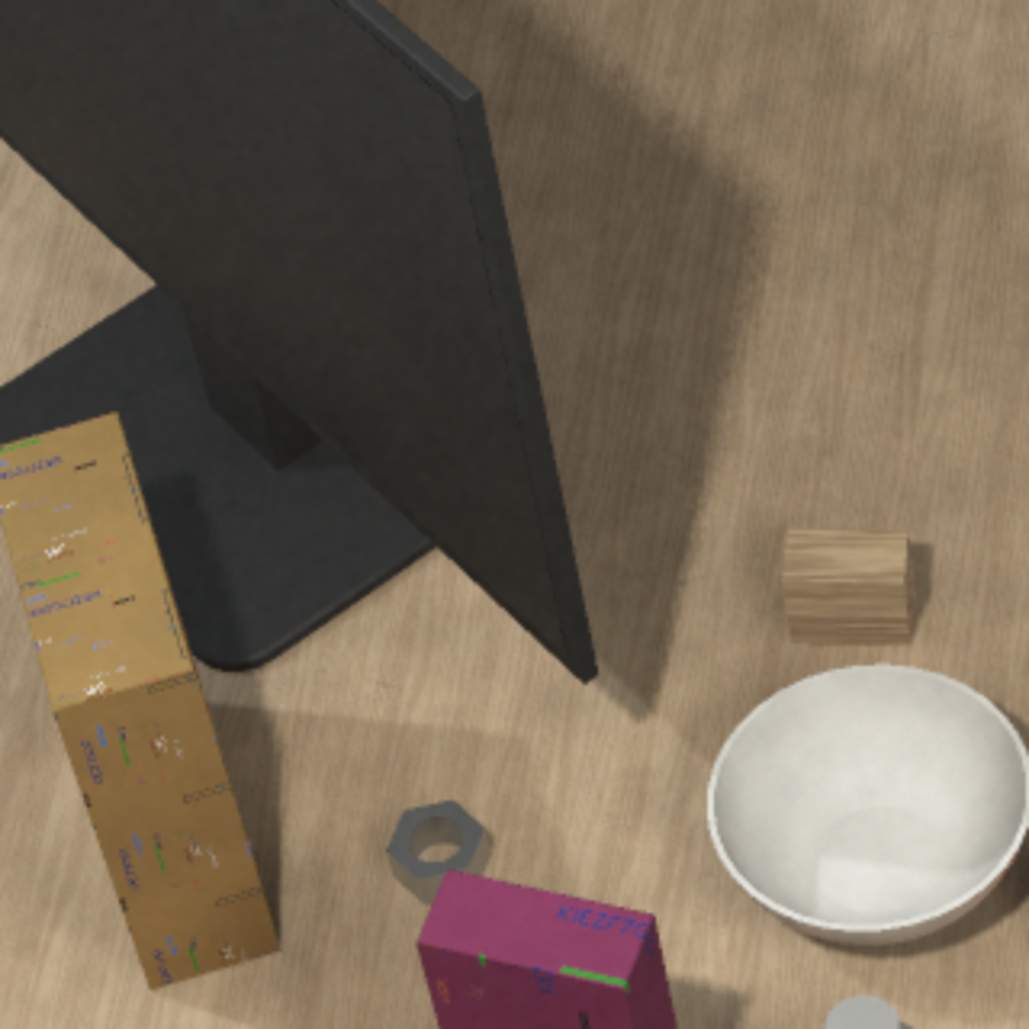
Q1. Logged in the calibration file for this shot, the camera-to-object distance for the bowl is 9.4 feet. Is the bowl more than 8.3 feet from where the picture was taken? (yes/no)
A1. Yes

